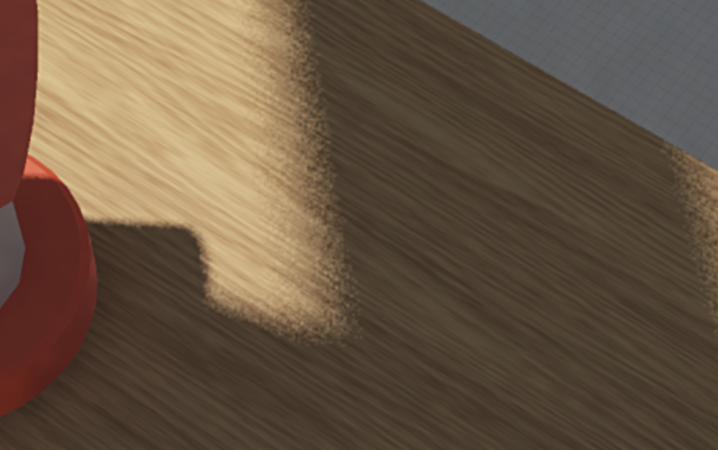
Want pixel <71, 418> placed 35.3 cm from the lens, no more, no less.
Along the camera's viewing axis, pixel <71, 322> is 115.4 cm out.
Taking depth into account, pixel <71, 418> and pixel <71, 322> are 4.5 cm apart.
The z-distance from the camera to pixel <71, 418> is 116.3 cm.
